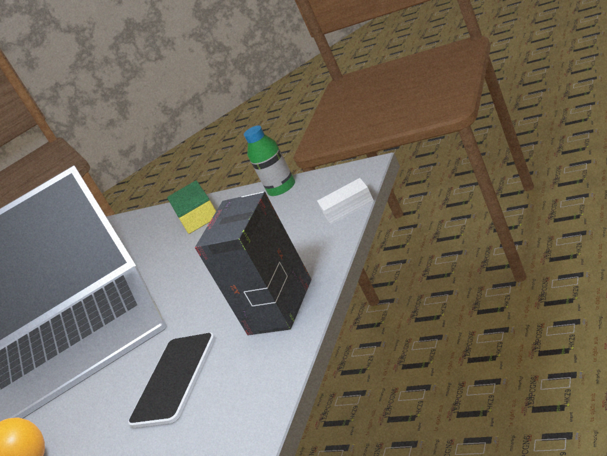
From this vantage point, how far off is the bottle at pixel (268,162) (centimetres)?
136.8 centimetres from the camera.
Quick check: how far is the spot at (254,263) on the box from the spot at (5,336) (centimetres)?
roughly 52.8 centimetres
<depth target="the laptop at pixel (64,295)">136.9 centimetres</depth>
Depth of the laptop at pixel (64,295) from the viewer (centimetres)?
The depth is 136.9 centimetres.
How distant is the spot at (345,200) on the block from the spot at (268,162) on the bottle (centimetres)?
It comes to 18 centimetres.
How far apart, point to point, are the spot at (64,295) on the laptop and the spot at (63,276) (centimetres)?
Straight line: 2.9 centimetres.
